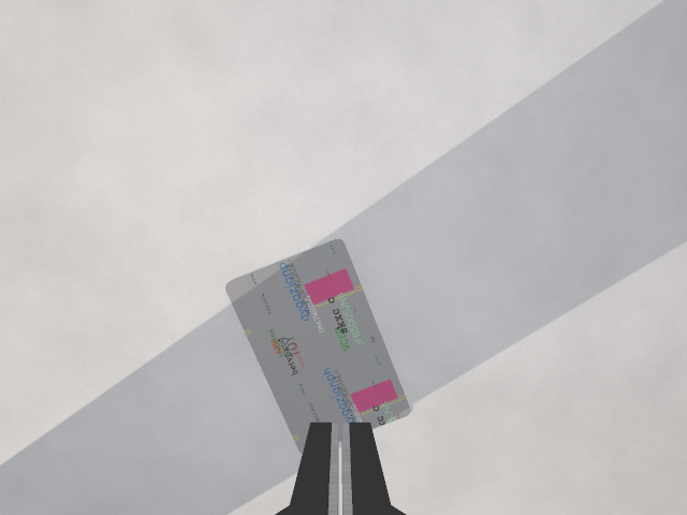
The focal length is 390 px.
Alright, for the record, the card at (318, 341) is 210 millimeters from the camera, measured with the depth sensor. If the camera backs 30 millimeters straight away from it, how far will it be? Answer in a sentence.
Going by the figure you gave, it's 240 millimeters.

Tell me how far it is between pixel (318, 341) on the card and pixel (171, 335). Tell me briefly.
Straight line: 79 millimeters.

